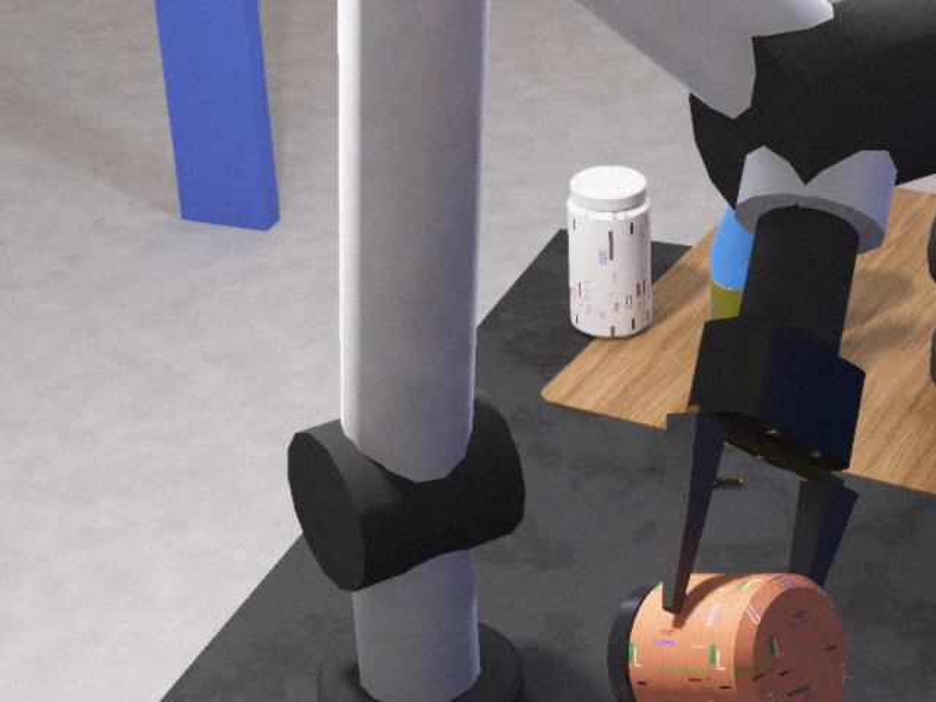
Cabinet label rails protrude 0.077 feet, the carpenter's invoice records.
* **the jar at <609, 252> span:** 0.5 feet
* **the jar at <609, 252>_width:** 0.2 feet
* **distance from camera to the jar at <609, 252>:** 6 feet
